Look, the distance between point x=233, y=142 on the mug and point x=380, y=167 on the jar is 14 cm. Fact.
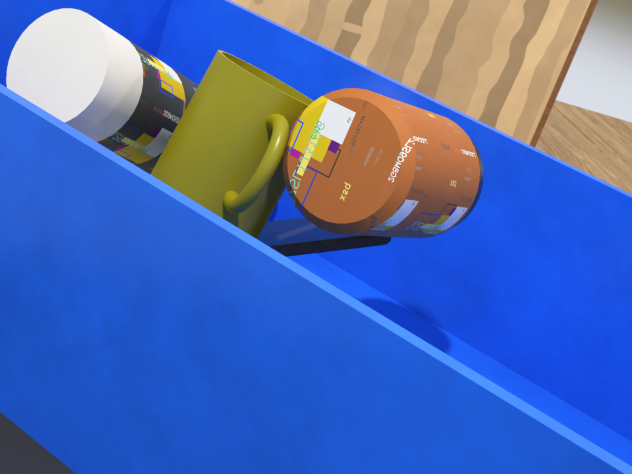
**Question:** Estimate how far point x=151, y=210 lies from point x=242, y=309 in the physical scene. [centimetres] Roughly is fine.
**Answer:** Approx. 9 cm.

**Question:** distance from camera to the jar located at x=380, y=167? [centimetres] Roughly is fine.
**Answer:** Approx. 82 cm.

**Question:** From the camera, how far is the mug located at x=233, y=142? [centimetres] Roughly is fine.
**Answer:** Approx. 89 cm.

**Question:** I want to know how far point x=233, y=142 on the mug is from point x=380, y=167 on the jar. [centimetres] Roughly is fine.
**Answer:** 14 cm.

